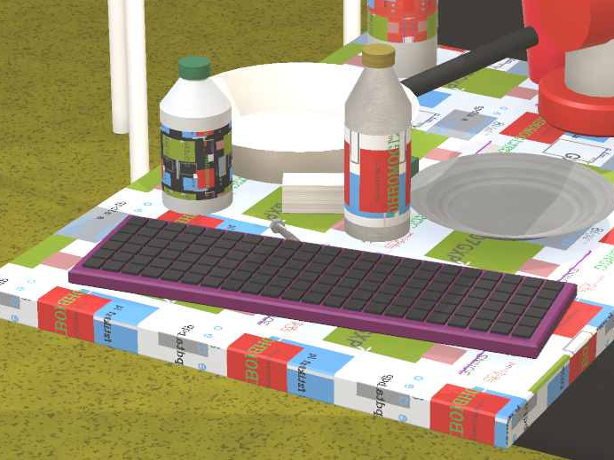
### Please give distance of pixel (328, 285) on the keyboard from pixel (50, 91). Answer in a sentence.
The direct distance between pixel (328, 285) on the keyboard and pixel (50, 91) works out to 2.18 meters.

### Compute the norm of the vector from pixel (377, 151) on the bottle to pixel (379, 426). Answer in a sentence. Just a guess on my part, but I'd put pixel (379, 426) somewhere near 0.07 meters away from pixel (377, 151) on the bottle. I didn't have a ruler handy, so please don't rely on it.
A string stretched from pixel (377, 151) on the bottle to pixel (379, 426) would measure 1.02 meters.

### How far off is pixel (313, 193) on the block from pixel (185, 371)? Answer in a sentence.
Measured in 3D, the distance from pixel (313, 193) on the block to pixel (185, 371) is 1.06 meters.

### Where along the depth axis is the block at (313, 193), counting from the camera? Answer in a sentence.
The block at (313, 193) sits 2.45 meters from the camera.

